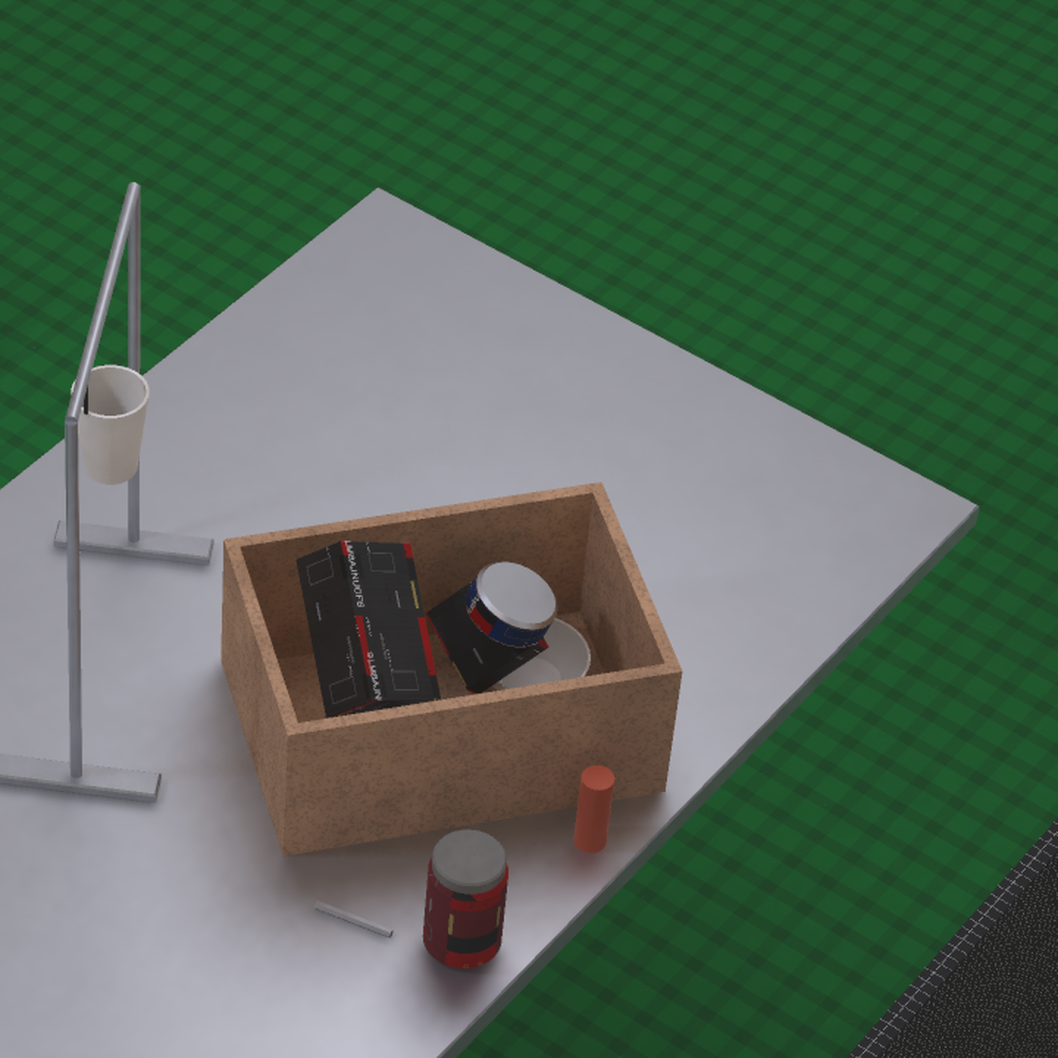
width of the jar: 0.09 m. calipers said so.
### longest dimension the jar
0.17 m

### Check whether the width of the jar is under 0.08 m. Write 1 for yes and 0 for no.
0

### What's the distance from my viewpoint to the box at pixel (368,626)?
4.69 m

